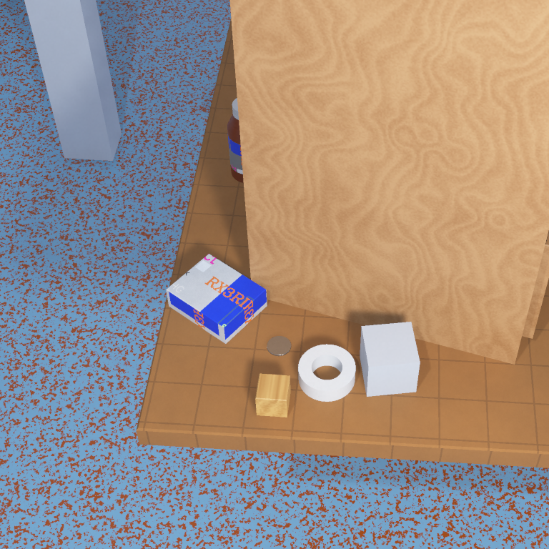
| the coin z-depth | 105.9 centimeters |
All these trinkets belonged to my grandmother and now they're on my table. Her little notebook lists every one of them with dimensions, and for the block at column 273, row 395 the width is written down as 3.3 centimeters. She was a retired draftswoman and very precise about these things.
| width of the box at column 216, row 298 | 8.8 centimeters |
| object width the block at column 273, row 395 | 3.3 centimeters |
